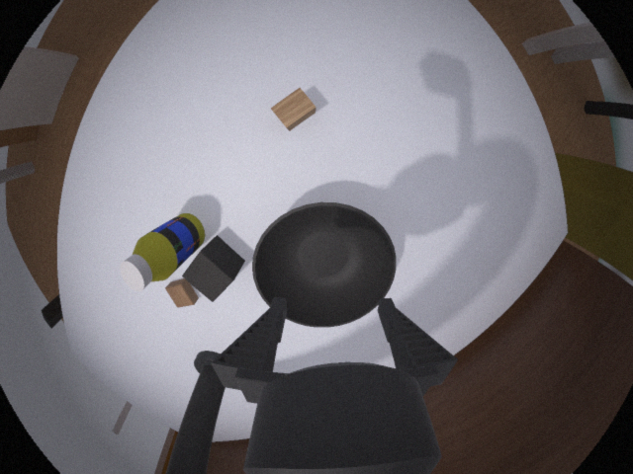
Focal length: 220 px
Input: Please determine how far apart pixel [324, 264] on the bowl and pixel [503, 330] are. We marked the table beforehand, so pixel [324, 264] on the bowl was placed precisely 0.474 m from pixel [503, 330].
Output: 0.474 m
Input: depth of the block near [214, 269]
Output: About 0.215 m
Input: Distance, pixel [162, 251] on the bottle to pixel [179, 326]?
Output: About 0.232 m
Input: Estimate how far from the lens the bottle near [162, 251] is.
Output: About 0.169 m
